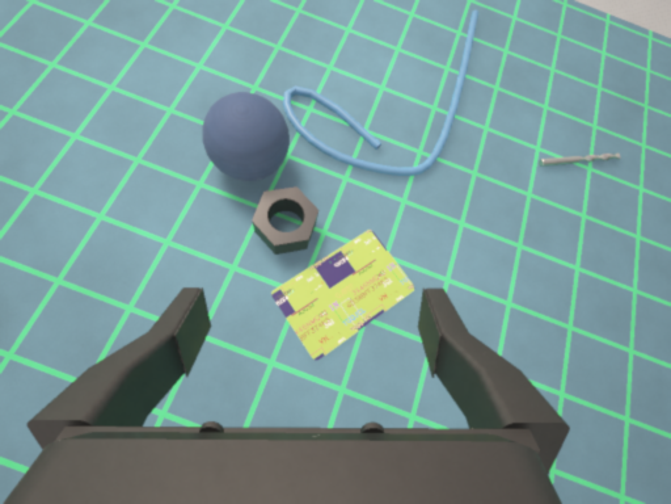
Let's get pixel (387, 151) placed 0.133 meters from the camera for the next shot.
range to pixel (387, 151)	0.287 meters.
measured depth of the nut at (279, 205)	0.249 meters.
